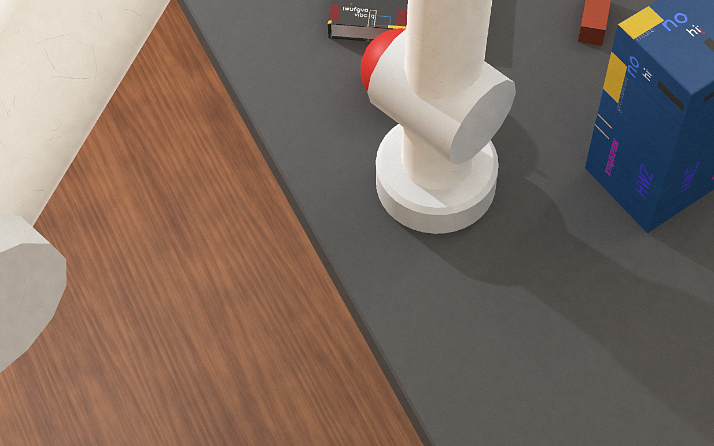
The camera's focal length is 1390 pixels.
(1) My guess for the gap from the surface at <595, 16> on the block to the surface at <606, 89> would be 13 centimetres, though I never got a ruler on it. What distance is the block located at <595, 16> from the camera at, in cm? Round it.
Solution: The range from the camera to the block located at <595, 16> is 115 centimetres.
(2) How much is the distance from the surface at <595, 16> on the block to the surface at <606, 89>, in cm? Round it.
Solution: The direct distance between the surface at <595, 16> on the block and the surface at <606, 89> works out to 16 centimetres.
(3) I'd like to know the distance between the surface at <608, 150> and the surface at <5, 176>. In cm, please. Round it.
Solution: The surface at <608, 150> and the surface at <5, 176> are 63 centimetres apart.
